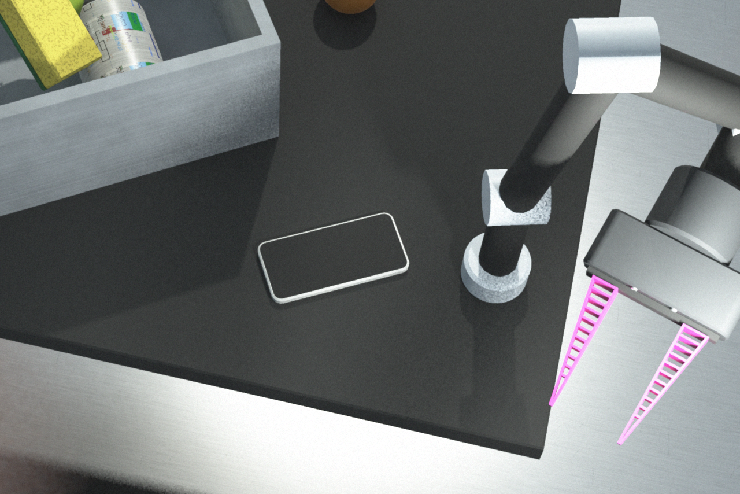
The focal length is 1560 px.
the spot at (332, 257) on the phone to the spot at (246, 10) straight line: 0.26 metres
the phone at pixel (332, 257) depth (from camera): 1.59 metres
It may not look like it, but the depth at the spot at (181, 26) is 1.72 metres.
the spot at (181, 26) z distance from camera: 1.72 metres
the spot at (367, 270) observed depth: 1.58 metres
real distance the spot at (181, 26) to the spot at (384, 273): 0.37 metres
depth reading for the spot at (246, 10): 1.56 metres
